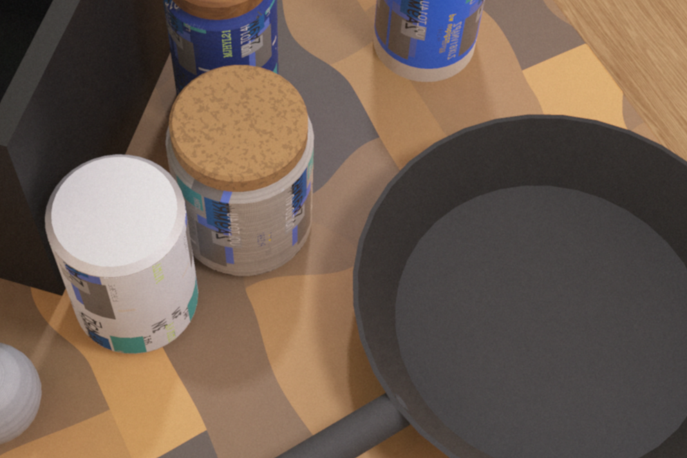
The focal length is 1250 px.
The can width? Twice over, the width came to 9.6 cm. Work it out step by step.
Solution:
Physical size = 9.6 cm (given)
There's nothing to calculate: the width is 9.6 cm.
